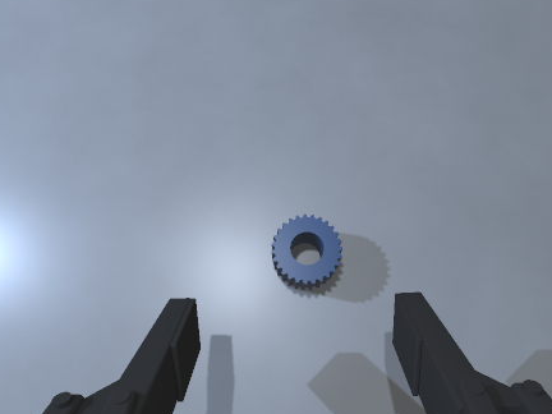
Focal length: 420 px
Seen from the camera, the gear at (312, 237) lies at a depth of 21.7 cm.
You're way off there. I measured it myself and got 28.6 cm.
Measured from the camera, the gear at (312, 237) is 28.6 cm away.
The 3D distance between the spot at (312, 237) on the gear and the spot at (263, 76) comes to 15.1 cm.
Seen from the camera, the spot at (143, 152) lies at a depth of 33.2 cm.
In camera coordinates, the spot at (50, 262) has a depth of 30.6 cm.
